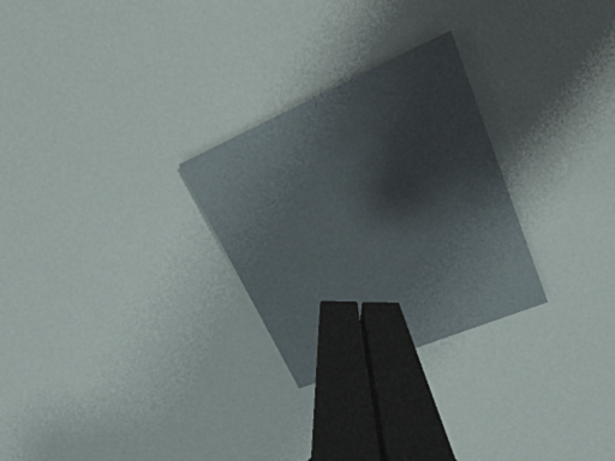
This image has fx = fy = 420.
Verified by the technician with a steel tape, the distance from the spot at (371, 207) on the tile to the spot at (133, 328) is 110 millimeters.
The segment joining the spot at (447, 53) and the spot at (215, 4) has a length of 77 millimeters.
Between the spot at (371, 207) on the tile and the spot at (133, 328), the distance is 110 millimeters.
